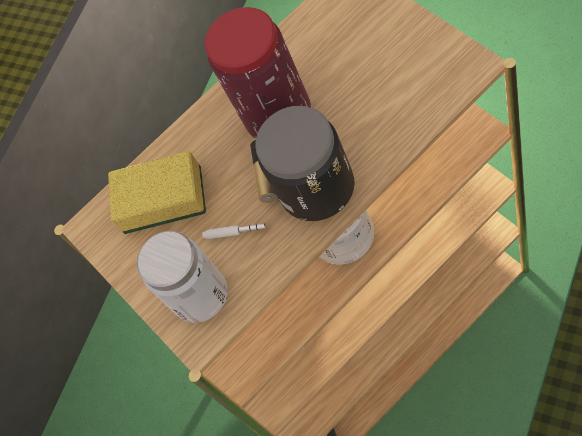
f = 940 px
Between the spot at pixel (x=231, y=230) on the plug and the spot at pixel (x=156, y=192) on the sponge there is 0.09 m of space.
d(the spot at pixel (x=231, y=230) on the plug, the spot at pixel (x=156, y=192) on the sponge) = 0.09 m.
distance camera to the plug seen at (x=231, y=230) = 0.973 m.
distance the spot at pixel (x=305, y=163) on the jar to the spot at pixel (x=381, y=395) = 0.68 m.
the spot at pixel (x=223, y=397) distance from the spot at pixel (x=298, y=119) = 0.309 m.
